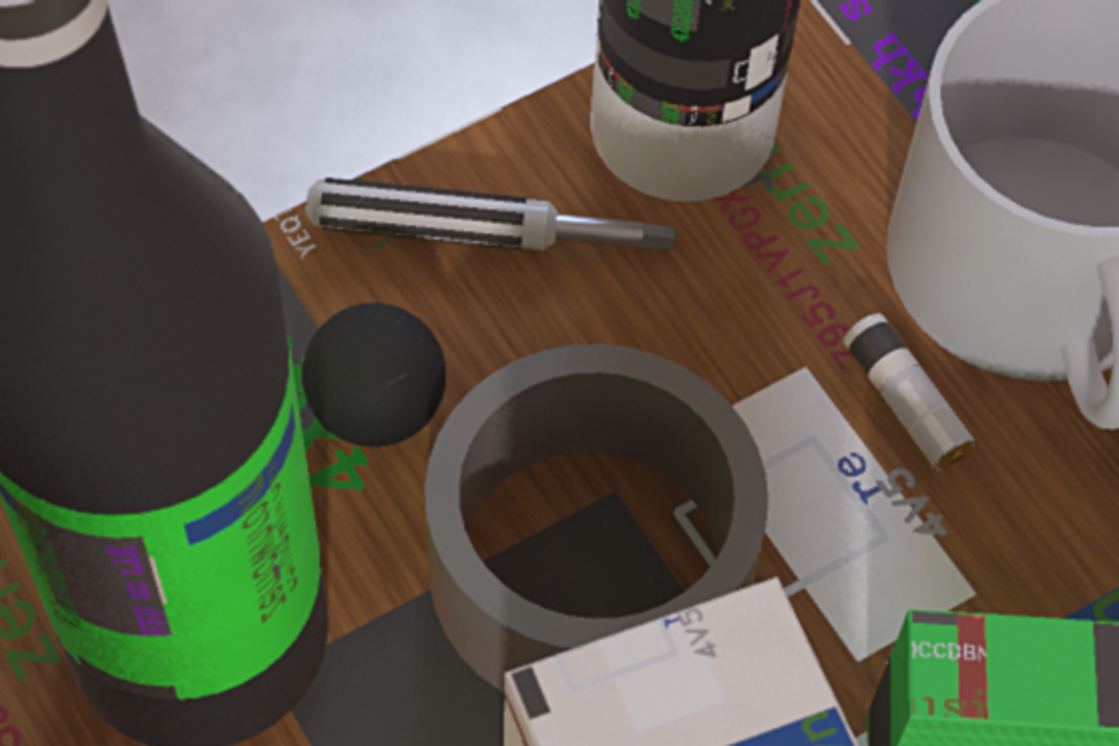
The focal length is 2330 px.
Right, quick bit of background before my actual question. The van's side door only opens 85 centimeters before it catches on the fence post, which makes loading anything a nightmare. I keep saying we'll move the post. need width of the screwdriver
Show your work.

Distance from the camera ≈ 72.6 cm
Edge pixels: (487, 246), (493, 194)
Size in the image = √((493 − 487)² + (246 − 194)²) = 52 px
True size = distance from the camera × size in the image / focal length = 72.6 × 52 / 2330 = 1.6 cm
